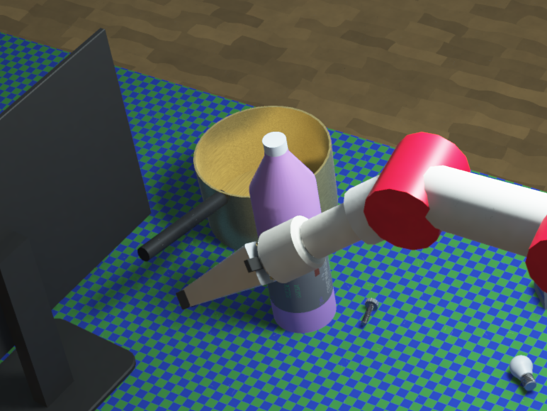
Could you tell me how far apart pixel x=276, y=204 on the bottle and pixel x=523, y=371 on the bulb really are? around 38 centimeters
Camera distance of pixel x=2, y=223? around 216 centimeters
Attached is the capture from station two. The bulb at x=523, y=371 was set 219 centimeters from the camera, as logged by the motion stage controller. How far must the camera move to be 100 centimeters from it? 119 centimeters
